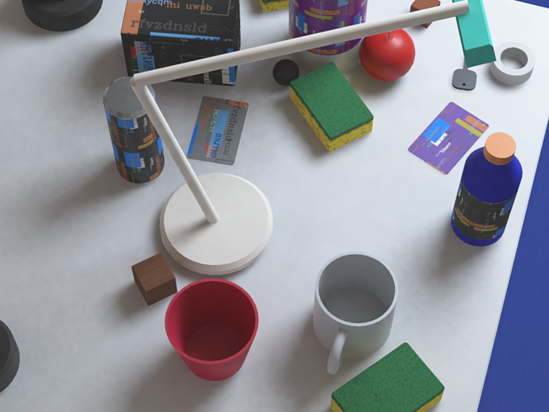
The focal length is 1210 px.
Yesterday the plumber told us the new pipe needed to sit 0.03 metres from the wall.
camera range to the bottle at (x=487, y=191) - 1.2 metres
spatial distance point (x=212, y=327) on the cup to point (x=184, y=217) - 0.13 metres
